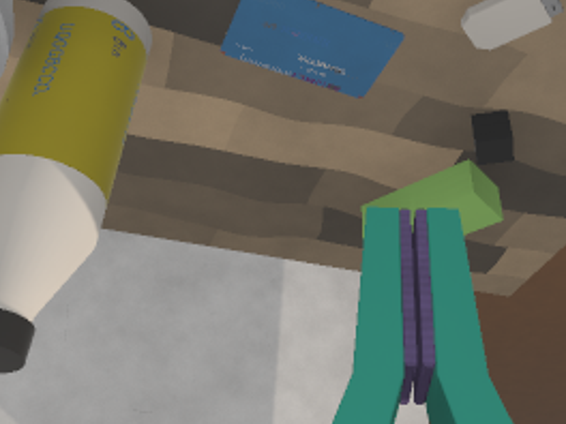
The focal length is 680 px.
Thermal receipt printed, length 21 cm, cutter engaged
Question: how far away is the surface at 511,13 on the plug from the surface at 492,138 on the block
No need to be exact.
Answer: 8 cm

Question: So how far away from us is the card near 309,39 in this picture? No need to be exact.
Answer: 36 cm

